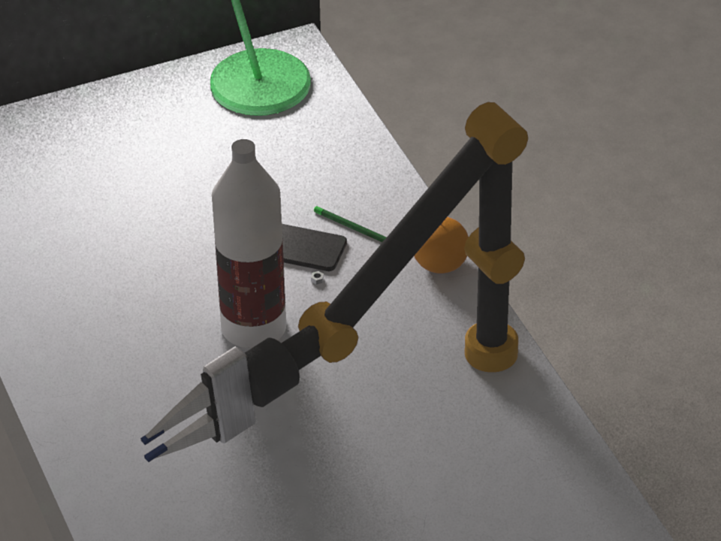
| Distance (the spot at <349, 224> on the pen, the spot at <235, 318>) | 0.3 m. |
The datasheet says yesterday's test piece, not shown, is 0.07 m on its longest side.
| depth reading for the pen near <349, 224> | 3.4 m. |
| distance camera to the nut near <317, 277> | 3.3 m. |
